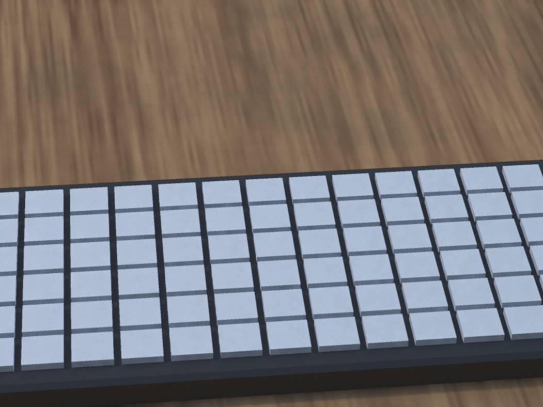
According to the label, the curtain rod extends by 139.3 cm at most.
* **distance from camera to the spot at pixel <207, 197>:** 75.1 cm.
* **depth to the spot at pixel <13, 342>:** 67.5 cm.
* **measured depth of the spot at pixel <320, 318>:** 68.7 cm.
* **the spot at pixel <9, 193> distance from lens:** 75.2 cm.
